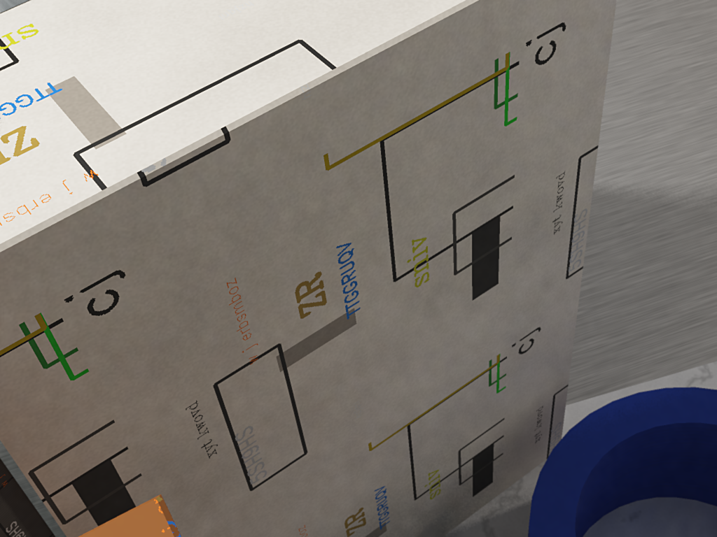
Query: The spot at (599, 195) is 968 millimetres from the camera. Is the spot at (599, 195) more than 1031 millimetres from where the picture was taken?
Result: No
